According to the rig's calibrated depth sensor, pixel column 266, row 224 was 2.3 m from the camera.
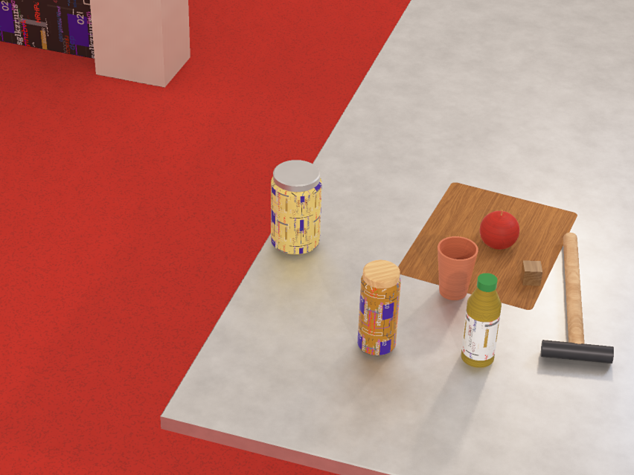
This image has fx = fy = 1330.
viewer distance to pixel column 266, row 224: 2.3 m.
